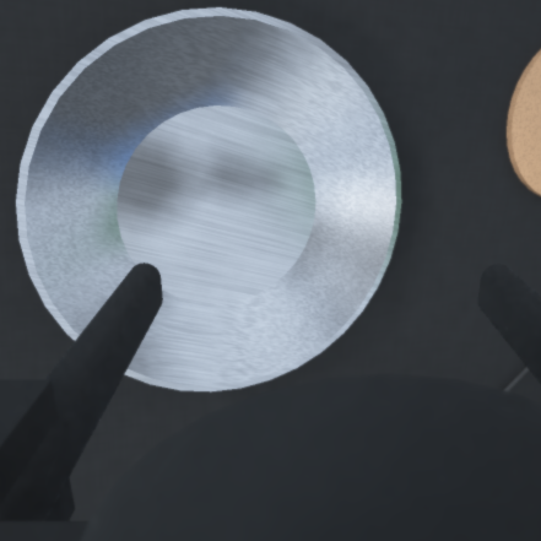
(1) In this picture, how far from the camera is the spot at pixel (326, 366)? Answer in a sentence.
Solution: The camera is 29 centimetres from the spot at pixel (326, 366).
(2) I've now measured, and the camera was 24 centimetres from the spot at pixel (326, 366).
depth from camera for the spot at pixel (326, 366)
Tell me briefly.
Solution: Depth: 24 centimetres.
